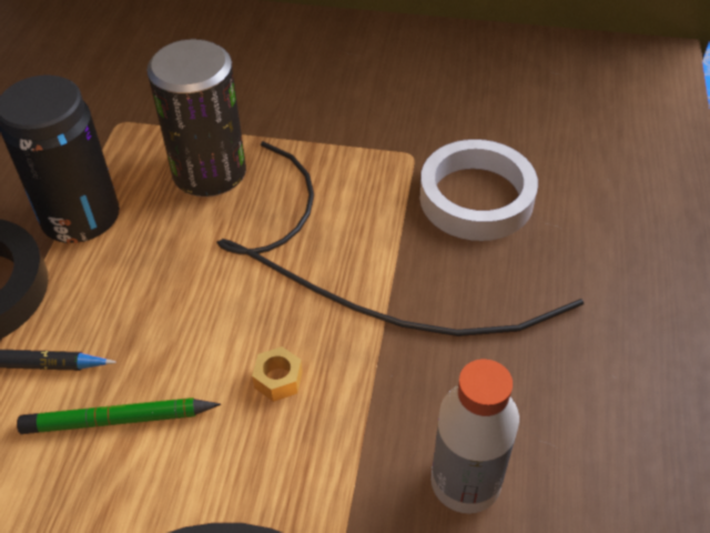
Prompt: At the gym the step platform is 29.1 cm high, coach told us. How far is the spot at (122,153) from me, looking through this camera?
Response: 78.9 cm.

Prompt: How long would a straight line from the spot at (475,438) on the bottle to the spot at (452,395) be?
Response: 2.8 cm.

